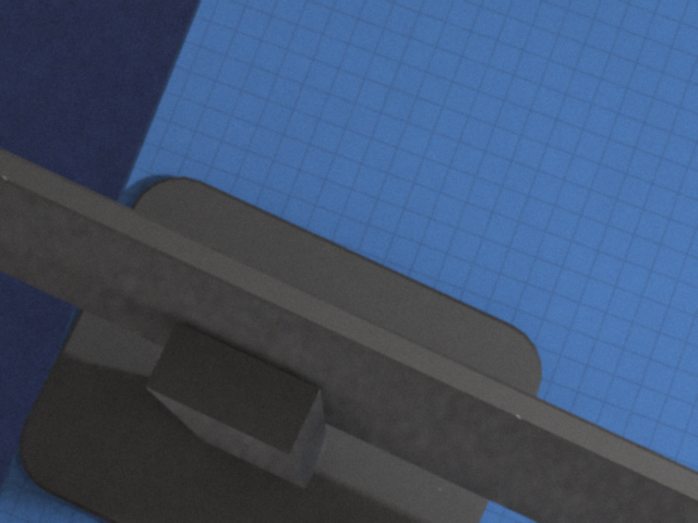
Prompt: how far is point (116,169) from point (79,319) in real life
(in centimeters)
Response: 89.2 cm

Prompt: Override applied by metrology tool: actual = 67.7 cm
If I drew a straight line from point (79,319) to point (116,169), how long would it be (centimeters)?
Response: 67.7 cm

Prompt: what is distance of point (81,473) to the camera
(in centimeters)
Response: 70.3 cm

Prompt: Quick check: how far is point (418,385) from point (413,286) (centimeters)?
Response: 31.4 cm

